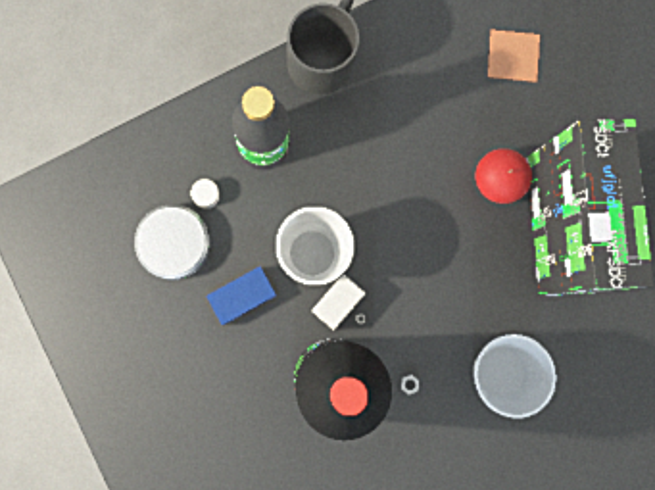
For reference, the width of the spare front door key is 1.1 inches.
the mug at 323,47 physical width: 3.5 inches
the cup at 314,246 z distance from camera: 44.9 inches
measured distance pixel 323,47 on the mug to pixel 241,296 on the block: 12.5 inches
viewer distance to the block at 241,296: 43.4 inches
